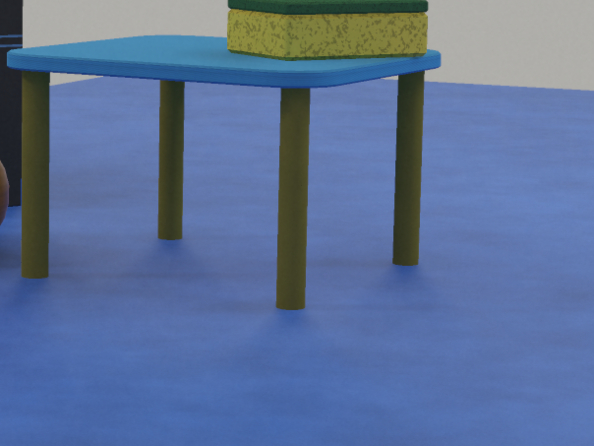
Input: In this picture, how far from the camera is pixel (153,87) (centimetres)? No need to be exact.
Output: 202
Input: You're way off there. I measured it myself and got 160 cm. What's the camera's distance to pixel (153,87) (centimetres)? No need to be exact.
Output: 160
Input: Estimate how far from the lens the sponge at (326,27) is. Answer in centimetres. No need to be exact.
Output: 79
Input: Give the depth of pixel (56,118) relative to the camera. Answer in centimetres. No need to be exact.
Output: 137
